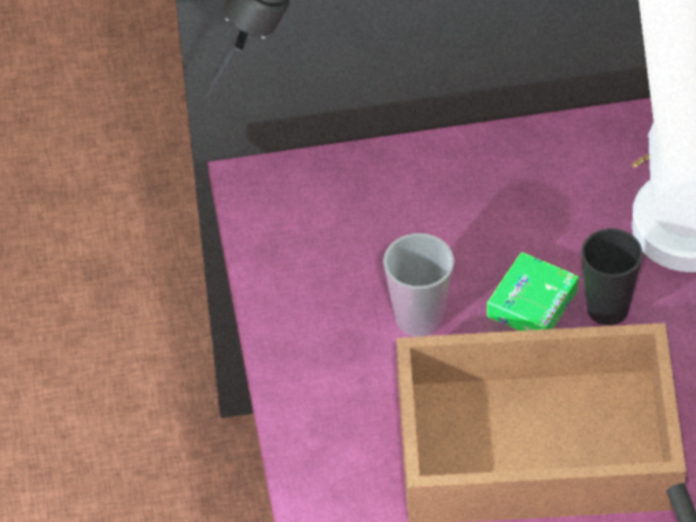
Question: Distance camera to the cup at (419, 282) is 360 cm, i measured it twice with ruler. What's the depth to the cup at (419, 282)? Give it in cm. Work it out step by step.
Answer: Distance from the camera ≈ 360.0 cm (from the question)
So the depth is 360.0 cm.
